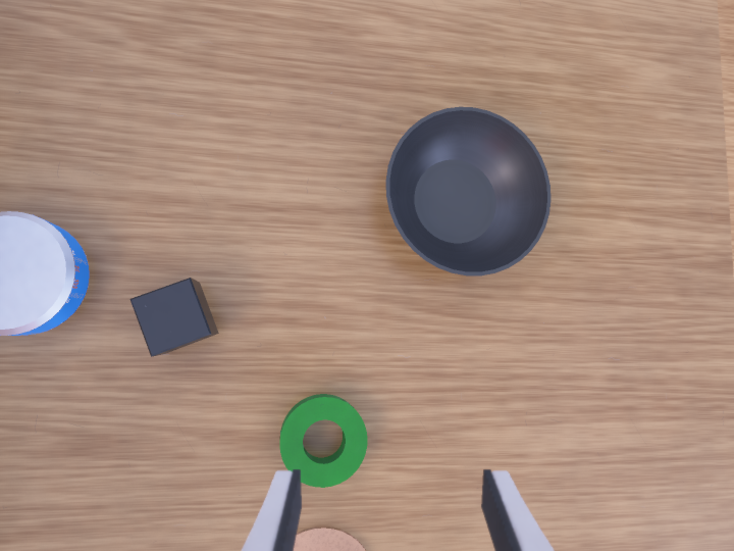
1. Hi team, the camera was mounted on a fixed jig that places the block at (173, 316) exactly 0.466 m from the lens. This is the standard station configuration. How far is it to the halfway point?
0.233 m.
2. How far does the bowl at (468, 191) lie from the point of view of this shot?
0.581 m.
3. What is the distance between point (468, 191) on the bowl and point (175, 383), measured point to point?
0.379 m.
